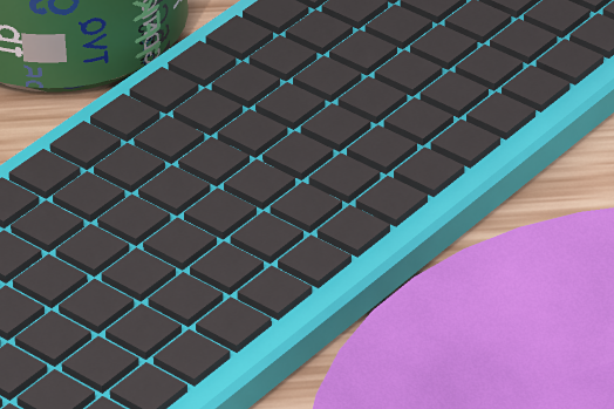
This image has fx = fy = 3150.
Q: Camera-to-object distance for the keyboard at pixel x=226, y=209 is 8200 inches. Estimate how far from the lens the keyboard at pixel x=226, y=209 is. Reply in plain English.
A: That 8200 inches doesn't fit this picture. I'd estimate 38.6 inches.
